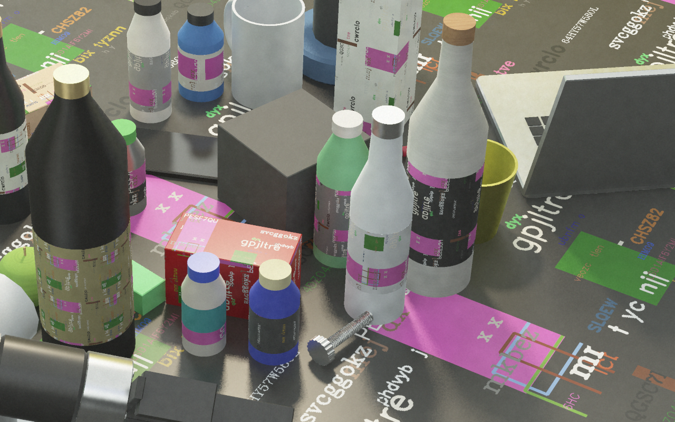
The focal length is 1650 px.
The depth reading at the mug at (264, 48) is 1.85 m.
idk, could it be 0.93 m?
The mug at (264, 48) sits 1.85 m from the camera.
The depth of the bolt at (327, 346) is 1.56 m.
